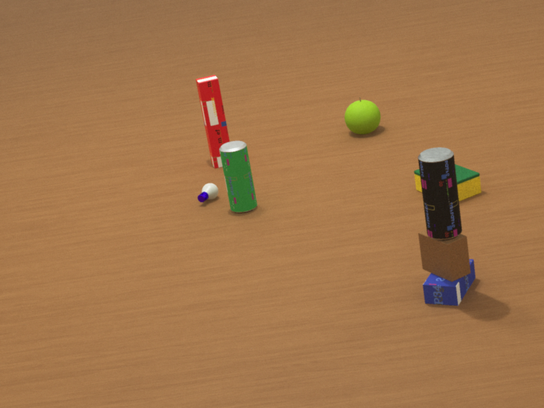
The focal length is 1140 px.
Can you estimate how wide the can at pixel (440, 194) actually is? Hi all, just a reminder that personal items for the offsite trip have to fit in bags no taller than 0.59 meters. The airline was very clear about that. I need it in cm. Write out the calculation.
Depth ≈ 170.8 cm
Edges: (422, 196), (457, 192)
Span in the image = √((457 − 422)² + (196 − 192)²) = 35 px
True span = depth × span in the image ÷ focal length = 170.8 × 35 ÷ 1140 = 5.2 cm
